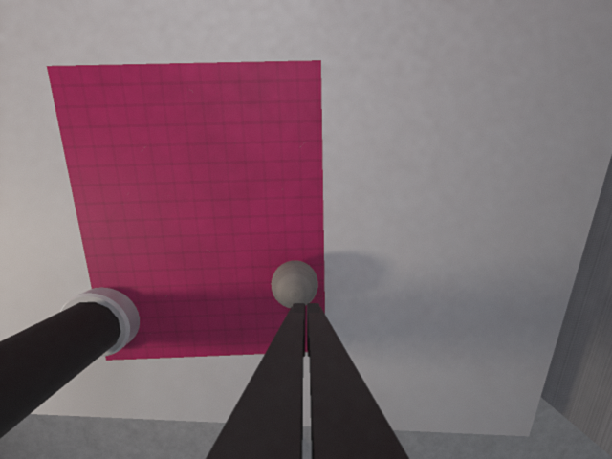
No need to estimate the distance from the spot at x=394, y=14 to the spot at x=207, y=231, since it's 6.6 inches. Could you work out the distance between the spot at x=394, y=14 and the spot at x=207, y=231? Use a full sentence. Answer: The direct distance between the spot at x=394, y=14 and the spot at x=207, y=231 works out to 6.6 inches.
